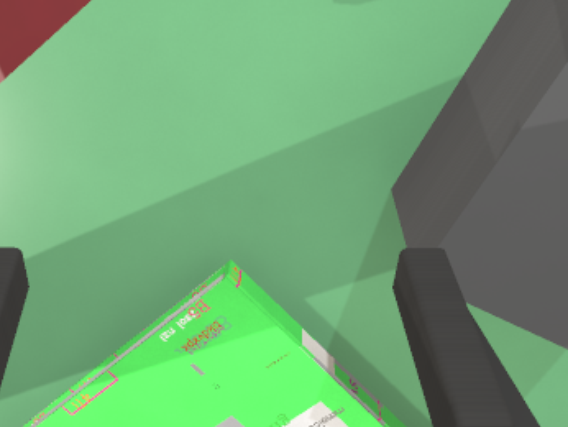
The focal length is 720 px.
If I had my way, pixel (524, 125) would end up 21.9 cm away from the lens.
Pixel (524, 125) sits 16.7 cm from the camera.
